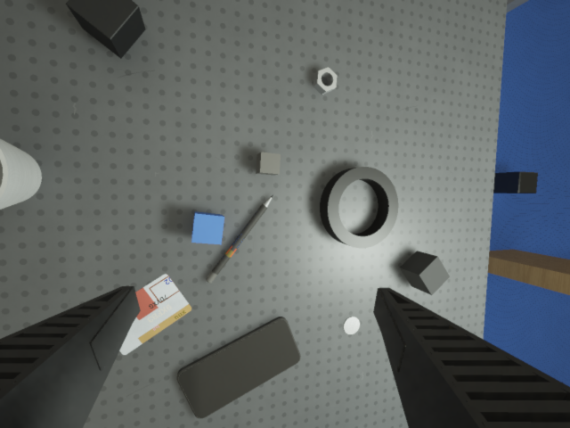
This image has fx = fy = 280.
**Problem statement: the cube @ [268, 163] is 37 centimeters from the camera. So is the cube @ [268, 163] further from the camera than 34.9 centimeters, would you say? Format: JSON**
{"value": true}

